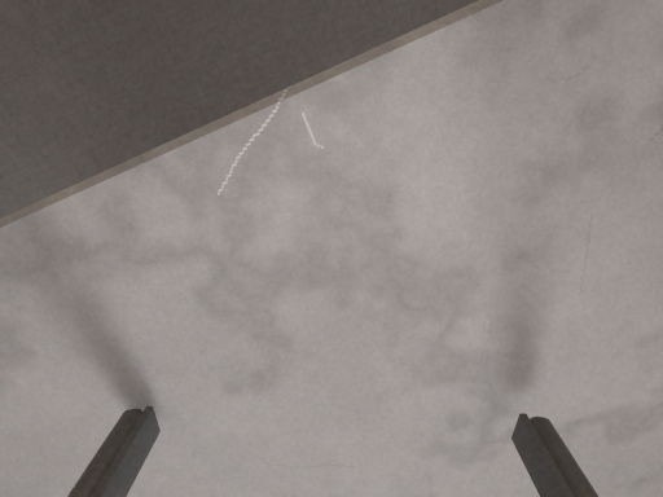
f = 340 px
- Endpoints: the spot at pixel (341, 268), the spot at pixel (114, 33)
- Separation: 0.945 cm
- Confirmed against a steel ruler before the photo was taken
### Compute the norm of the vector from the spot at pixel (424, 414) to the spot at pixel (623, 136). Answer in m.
around 0.093m

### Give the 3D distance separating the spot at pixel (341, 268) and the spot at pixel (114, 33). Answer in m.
That 0.945 cm doesn't fit this picture. I'd estimate 0.945m.

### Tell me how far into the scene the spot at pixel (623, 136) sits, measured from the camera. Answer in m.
around 0.077m

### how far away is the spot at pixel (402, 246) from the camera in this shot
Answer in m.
around 0.086m

